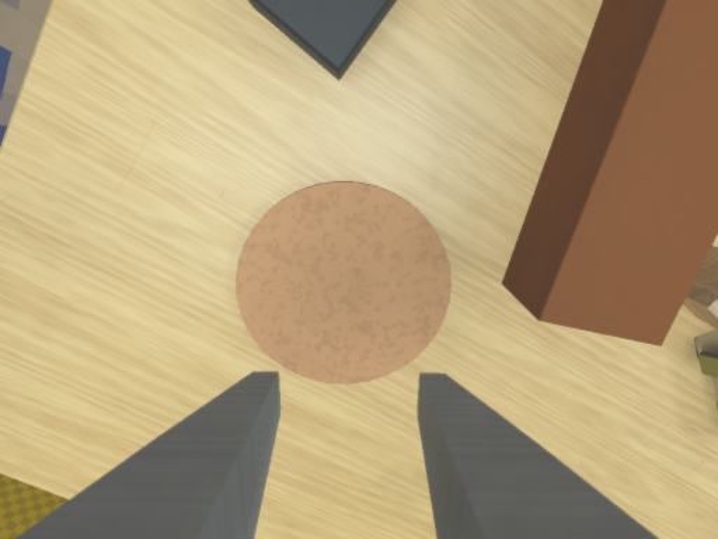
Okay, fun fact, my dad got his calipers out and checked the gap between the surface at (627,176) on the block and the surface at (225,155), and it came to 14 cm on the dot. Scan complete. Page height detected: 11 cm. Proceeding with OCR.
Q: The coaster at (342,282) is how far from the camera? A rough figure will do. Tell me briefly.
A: 18 cm.
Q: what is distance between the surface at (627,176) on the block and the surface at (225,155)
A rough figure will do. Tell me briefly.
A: 14 cm, as you mentioned.
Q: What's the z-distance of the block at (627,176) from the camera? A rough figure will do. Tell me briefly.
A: Depth: 14 cm.
